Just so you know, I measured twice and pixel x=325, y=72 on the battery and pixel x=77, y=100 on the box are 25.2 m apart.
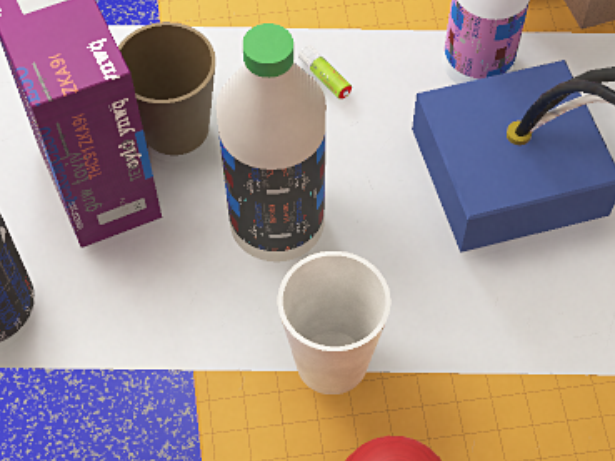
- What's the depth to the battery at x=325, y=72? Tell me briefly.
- Approximately 90.4 centimetres.
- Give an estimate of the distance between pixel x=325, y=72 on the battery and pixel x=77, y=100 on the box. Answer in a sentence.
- Roughly 25.2 centimetres. The 25.2 m figure must have the wrong number or unit.
